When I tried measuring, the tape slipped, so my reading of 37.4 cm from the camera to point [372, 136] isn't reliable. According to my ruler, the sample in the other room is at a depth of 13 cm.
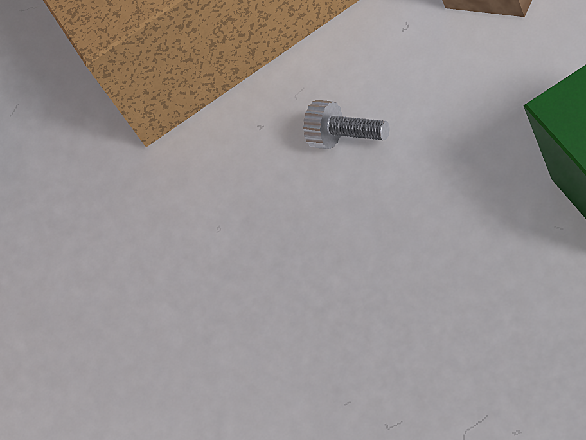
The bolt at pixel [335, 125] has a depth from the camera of 42.8 cm.
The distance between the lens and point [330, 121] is 42.9 cm.
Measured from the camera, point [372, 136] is 42.3 cm away.
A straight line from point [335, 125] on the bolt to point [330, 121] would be 0.2 cm long.
